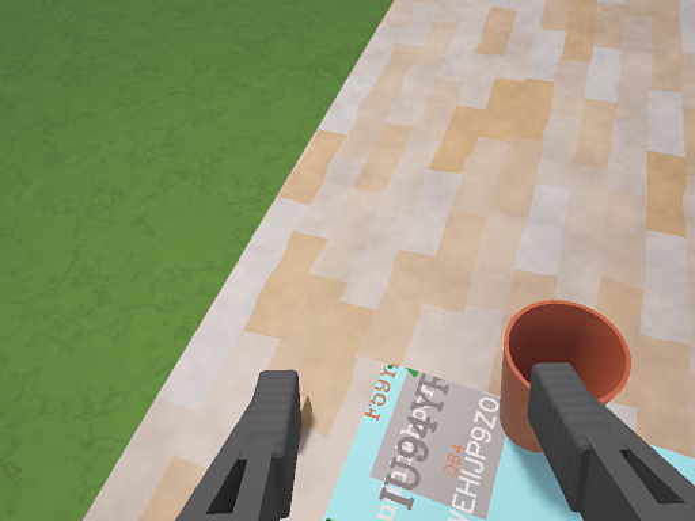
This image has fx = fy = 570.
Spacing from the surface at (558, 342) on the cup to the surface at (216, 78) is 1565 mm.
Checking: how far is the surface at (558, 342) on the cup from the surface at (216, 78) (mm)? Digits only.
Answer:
1565
